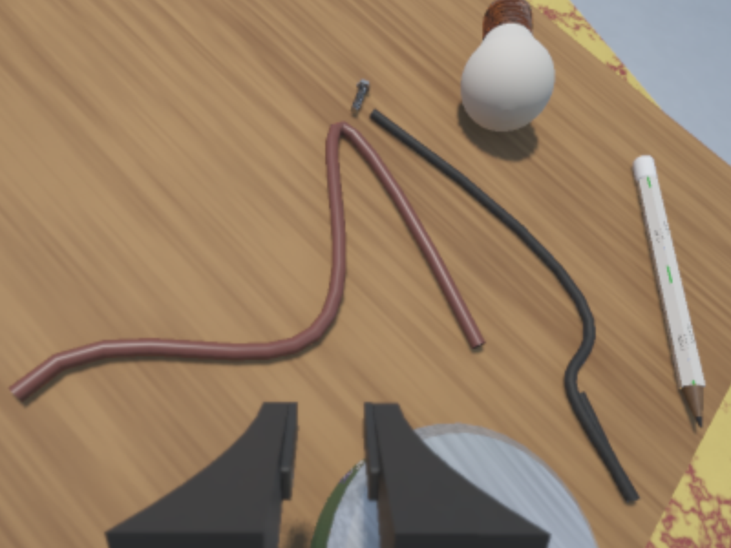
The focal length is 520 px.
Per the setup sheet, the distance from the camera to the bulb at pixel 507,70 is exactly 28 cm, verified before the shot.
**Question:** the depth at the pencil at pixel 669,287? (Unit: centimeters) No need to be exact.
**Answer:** Approximately 28 cm.

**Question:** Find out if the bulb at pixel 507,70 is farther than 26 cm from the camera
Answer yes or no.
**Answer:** Yes.

